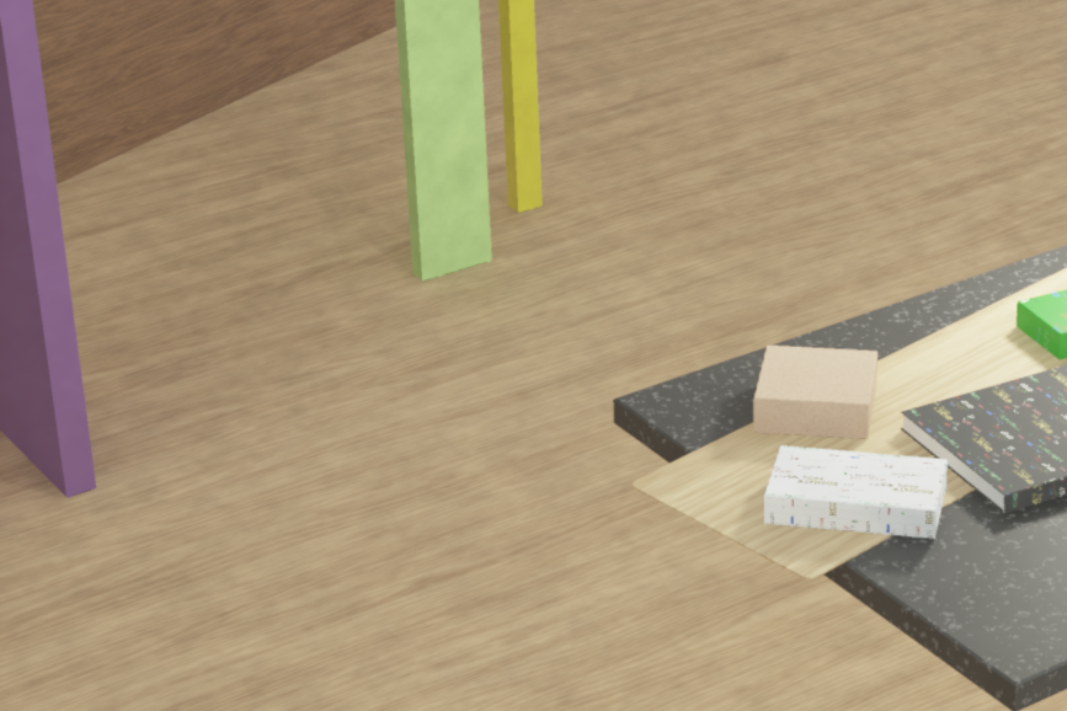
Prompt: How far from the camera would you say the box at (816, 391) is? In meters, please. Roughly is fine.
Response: 2.5 metres

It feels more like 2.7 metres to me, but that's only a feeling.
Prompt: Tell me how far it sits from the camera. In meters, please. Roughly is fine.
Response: 2.5 metres

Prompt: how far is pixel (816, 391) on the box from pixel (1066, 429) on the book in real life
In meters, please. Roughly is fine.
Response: 0.2 metres

